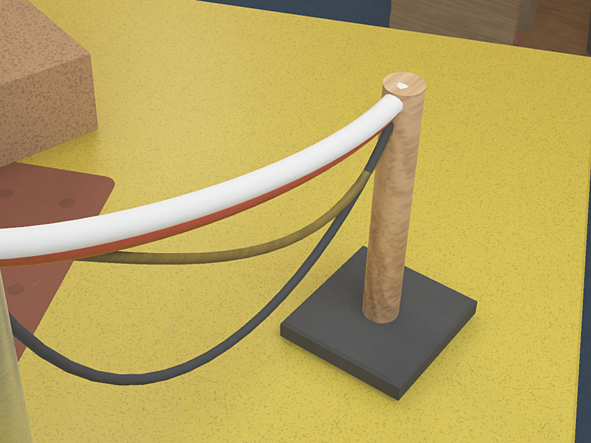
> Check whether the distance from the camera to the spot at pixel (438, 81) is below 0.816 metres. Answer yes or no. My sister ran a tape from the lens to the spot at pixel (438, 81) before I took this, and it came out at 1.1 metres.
no
